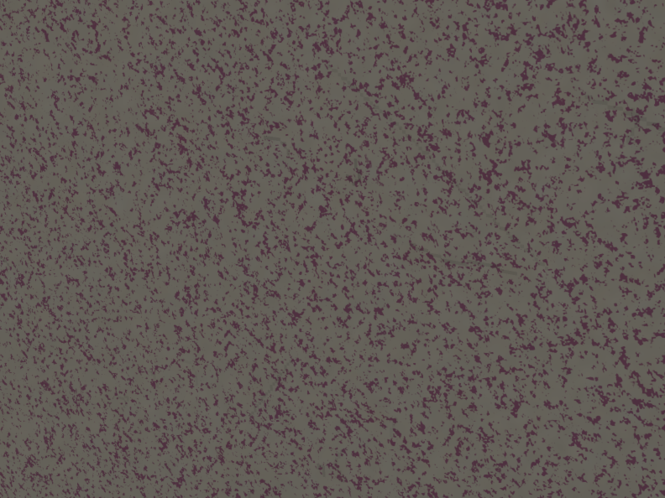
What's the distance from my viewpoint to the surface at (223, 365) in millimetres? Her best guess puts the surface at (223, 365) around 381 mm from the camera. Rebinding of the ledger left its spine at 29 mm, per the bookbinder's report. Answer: About 306 mm
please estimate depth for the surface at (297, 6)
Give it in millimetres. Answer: About 266 mm
